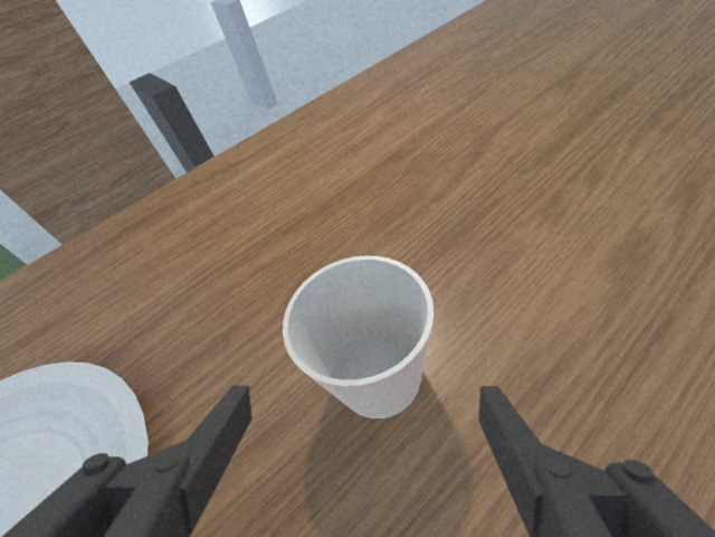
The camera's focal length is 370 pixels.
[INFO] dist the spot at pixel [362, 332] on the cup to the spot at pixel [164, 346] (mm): 182
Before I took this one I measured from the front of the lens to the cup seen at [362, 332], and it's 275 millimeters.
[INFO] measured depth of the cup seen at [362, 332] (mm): 275
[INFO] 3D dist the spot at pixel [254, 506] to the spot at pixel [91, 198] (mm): 1660
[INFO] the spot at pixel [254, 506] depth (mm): 229
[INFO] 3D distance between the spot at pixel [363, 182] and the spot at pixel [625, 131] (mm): 282
